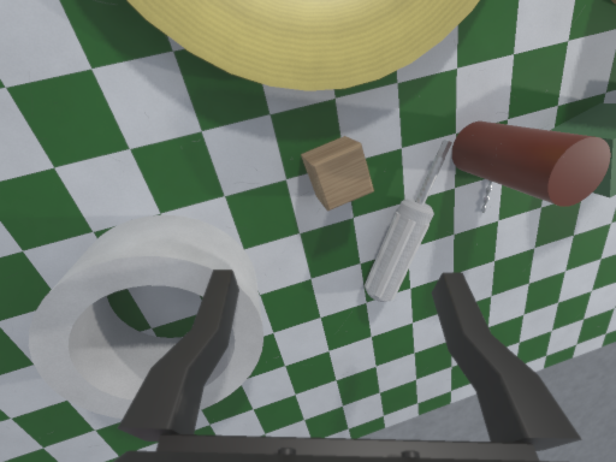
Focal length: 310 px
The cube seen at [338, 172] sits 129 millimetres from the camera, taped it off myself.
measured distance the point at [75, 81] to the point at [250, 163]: 71 millimetres
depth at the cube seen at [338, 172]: 129 millimetres
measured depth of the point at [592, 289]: 240 millimetres
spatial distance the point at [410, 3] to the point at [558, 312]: 253 millimetres
